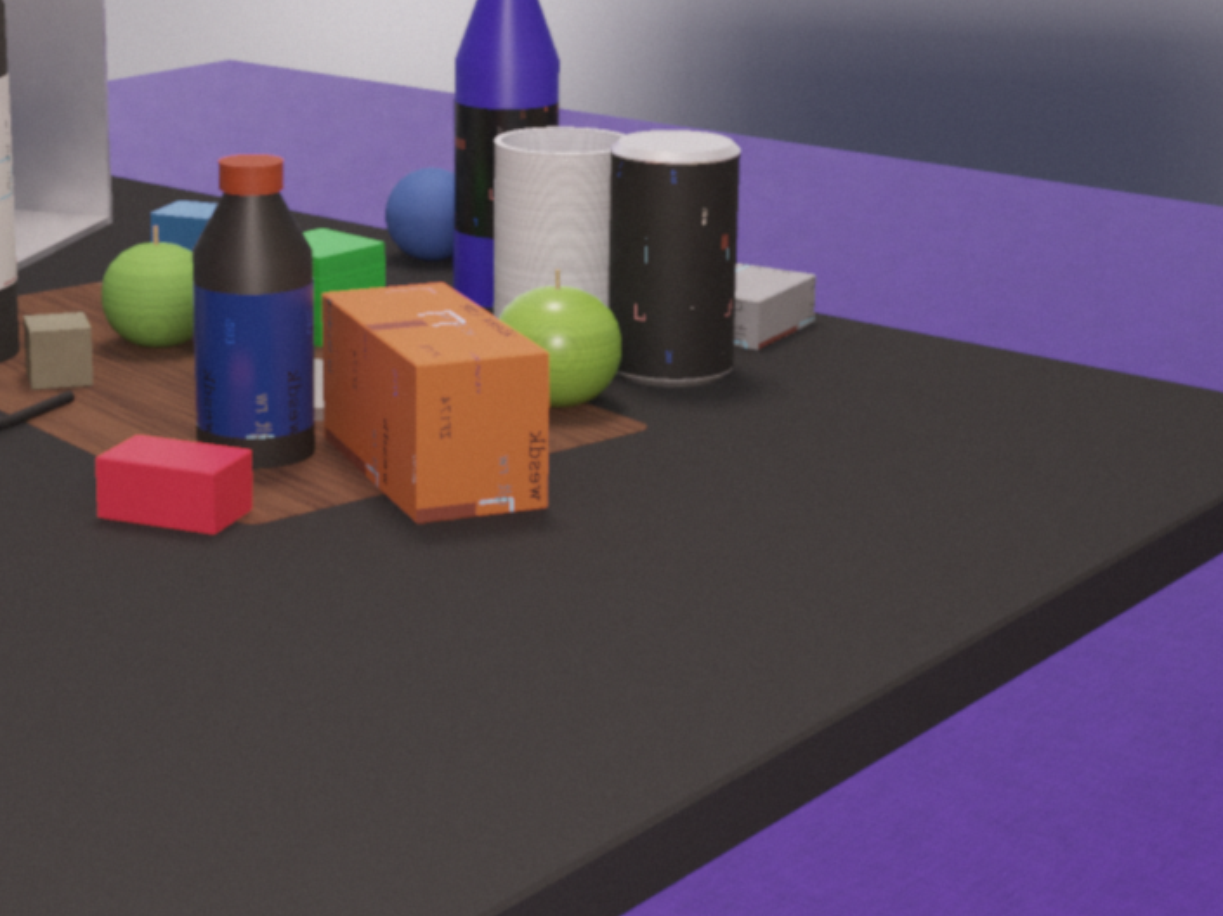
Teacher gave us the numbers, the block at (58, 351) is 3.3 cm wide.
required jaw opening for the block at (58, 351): 3.3 cm
